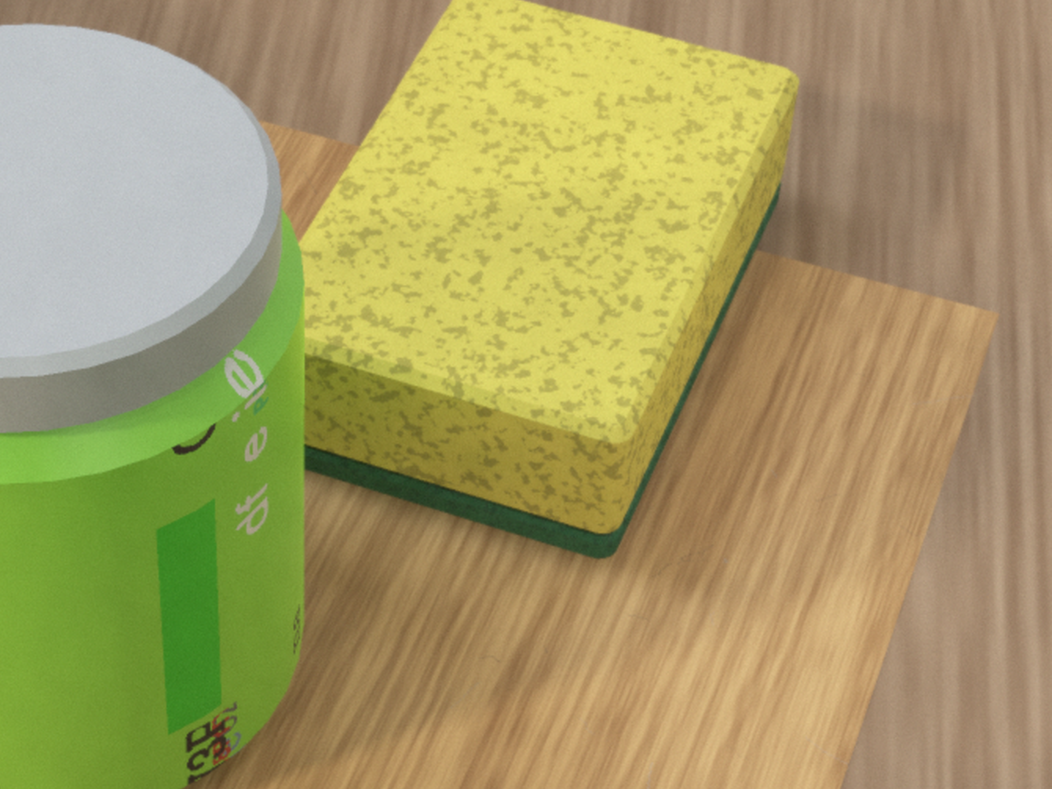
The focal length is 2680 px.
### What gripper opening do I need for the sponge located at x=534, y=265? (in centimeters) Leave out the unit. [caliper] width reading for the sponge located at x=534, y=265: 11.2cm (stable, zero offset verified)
11.2

